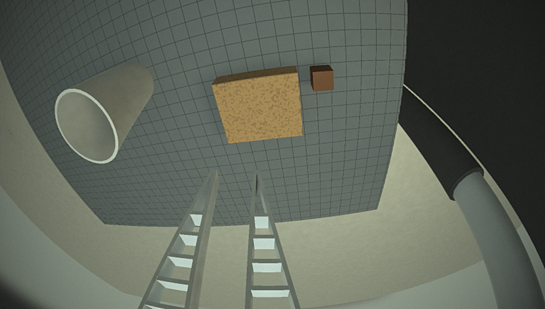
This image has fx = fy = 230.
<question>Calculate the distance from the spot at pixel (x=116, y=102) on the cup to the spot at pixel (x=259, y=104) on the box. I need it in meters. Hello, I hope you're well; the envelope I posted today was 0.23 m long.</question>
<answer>0.135</answer>
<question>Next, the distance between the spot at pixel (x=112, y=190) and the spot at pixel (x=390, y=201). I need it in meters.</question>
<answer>1.695</answer>
